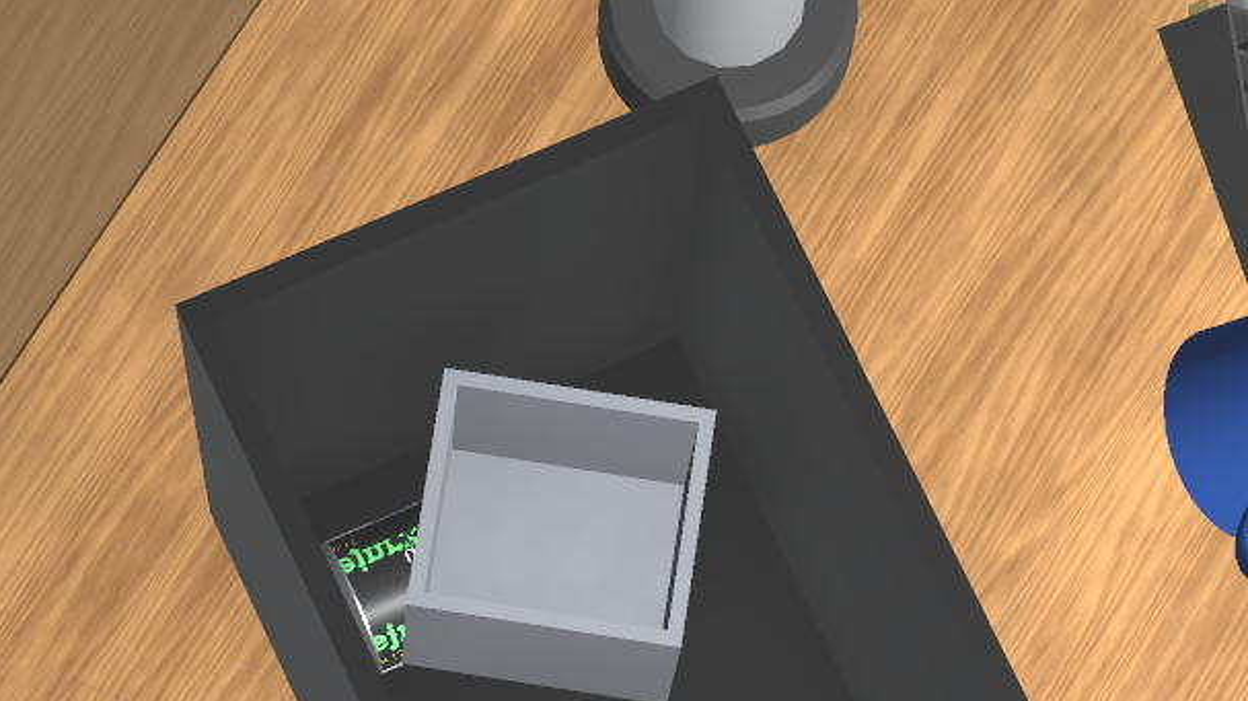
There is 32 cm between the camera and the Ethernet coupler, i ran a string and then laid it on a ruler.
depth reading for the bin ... 178 cm
